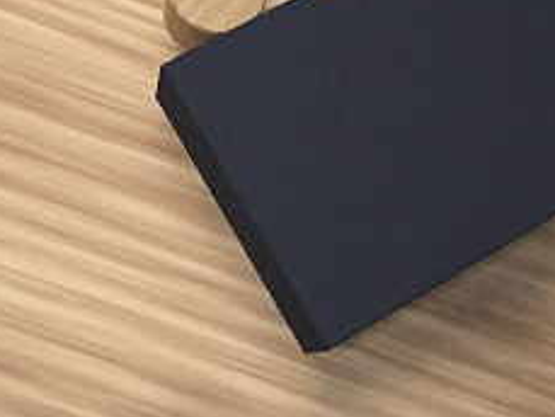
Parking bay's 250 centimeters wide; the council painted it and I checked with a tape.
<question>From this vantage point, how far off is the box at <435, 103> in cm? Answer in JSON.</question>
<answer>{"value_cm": 33}</answer>
